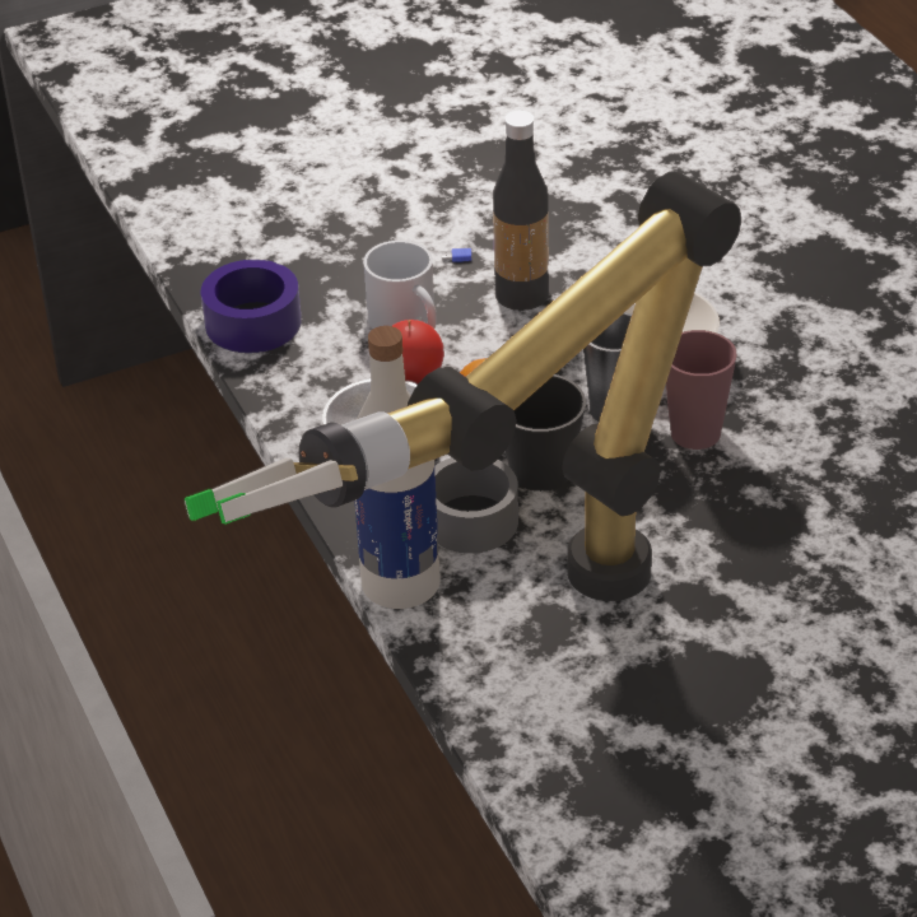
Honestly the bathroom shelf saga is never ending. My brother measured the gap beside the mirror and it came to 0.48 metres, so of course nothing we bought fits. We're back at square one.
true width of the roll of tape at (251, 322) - 0.1 metres
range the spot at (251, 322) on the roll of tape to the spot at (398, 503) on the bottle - 0.44 metres
